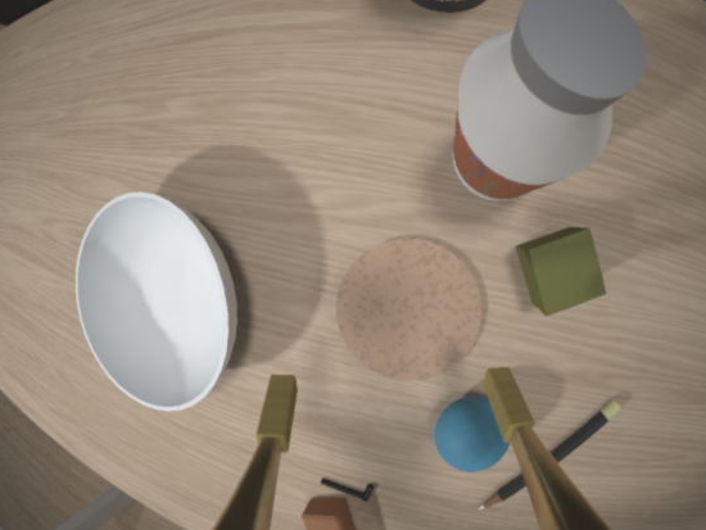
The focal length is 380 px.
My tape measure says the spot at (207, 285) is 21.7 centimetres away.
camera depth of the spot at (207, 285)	21.7 centimetres
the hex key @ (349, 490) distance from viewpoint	21 centimetres
